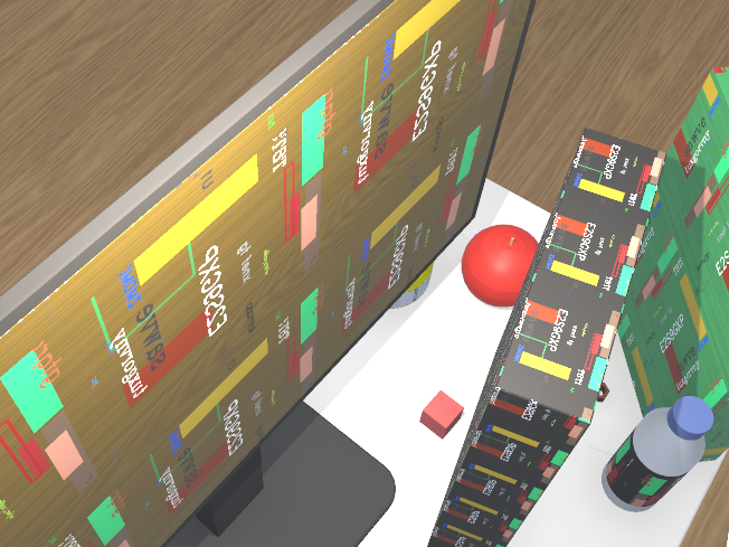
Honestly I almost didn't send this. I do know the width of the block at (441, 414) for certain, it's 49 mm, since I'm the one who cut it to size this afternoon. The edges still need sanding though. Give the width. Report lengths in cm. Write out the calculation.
Physical span = 4.9 cm (given)
There's nothing to calculate: the width is 4.9 cm.
